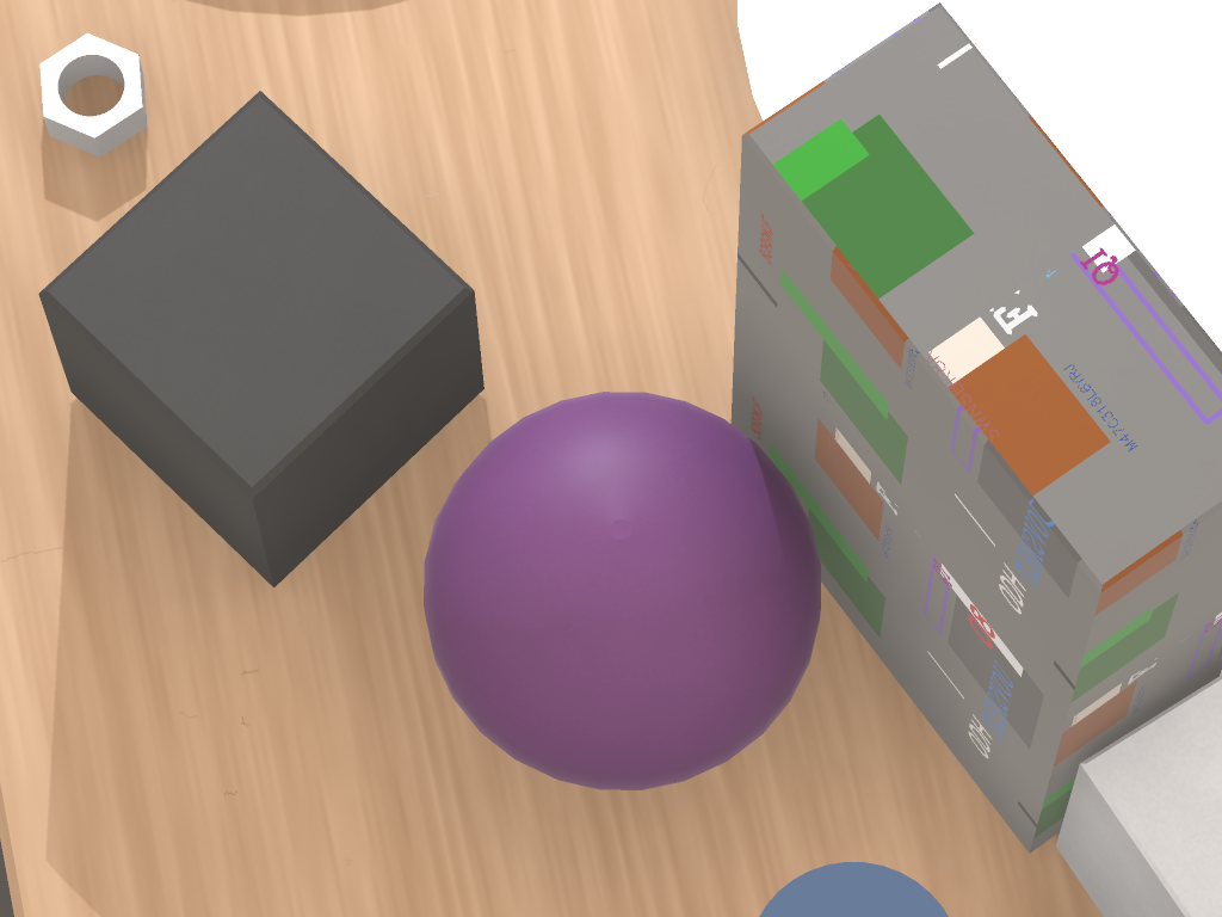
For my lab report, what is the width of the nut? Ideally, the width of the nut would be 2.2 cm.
2 cm

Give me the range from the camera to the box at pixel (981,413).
79.9 cm

